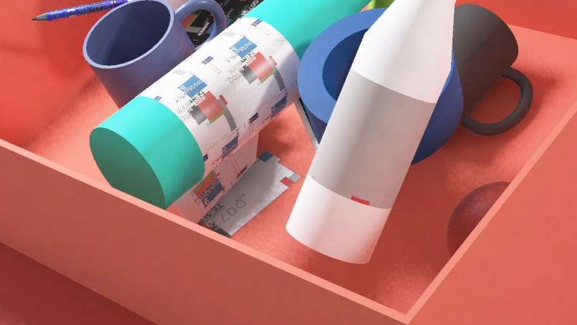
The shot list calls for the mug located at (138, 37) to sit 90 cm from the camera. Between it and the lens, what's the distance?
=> 106.2 cm
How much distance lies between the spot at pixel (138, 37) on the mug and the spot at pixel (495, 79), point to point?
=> 30.3 cm
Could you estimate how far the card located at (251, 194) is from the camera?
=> 104 cm
